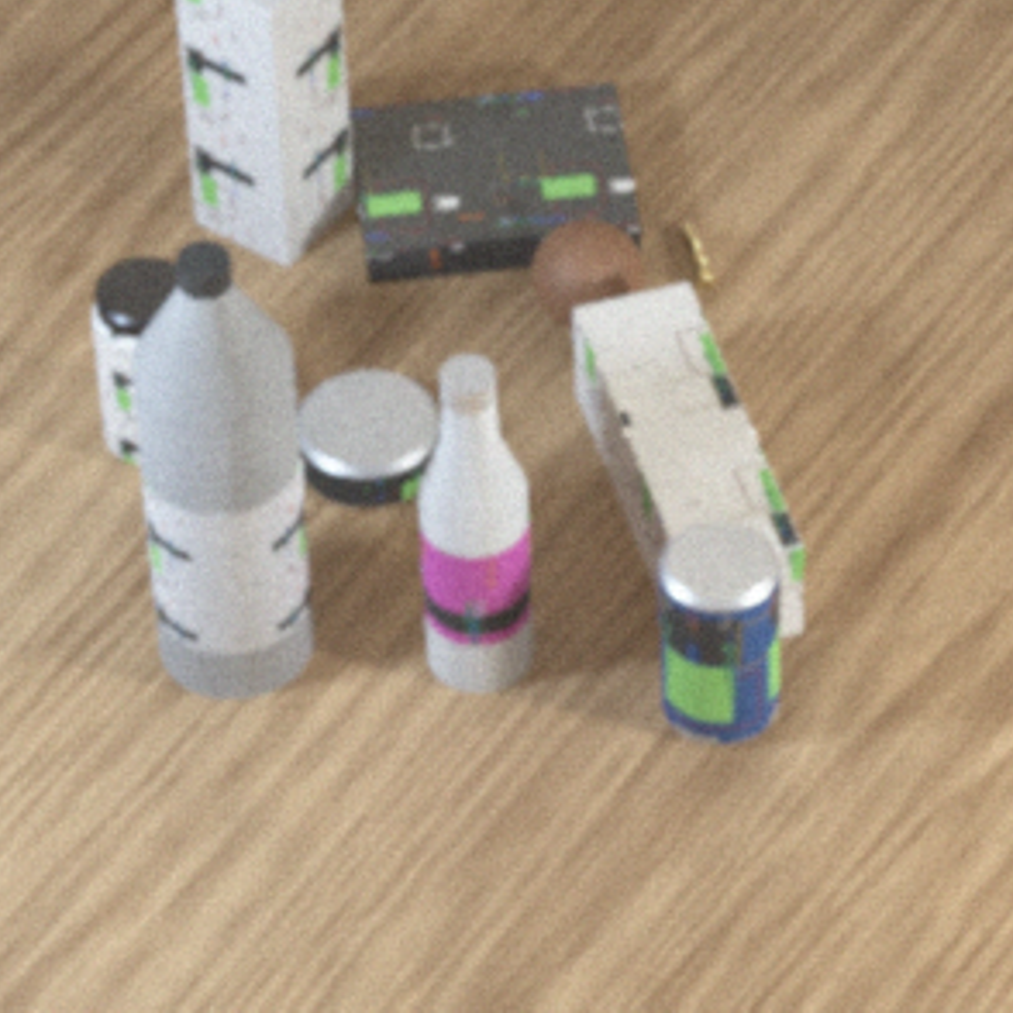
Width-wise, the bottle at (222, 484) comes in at 0.08 metres.
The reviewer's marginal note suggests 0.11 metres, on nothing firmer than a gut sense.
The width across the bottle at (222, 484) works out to 0.08 metres.
